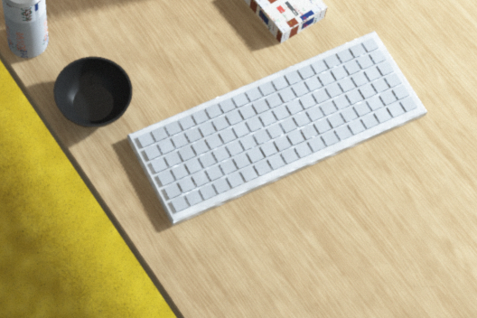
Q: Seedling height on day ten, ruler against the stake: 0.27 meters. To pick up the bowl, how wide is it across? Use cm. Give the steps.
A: Depth ~ 162.7 cm
Edges: (53, 92), (132, 92)
Size in the image = 132 - 53 = 79 px
Focal length ~ 1290 px
Actual size = depth * size in the image / focal length = 162.7 * 79 / 1290 = 10.0 cm
